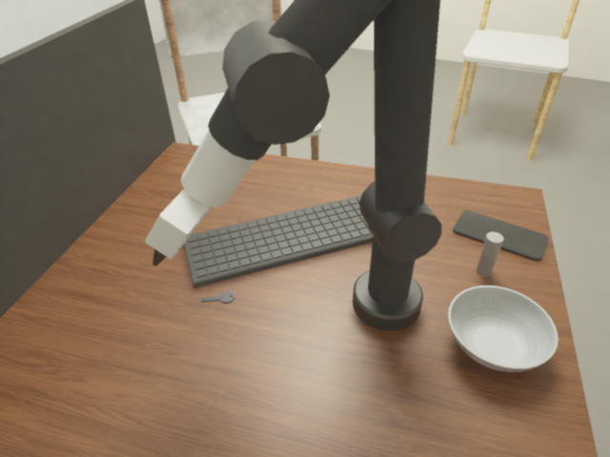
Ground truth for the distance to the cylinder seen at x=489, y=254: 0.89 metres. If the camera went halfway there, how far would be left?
0.445 metres
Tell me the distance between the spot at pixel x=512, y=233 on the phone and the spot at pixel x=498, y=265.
0.104 metres
